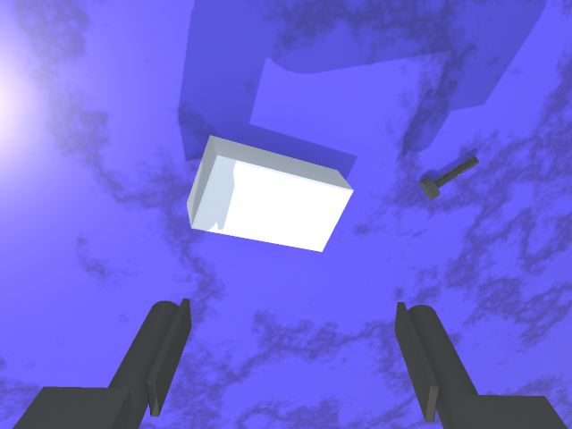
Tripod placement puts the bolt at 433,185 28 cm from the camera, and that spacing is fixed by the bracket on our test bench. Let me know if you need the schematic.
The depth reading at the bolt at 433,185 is 28 cm.
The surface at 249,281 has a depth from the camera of 29.6 cm.
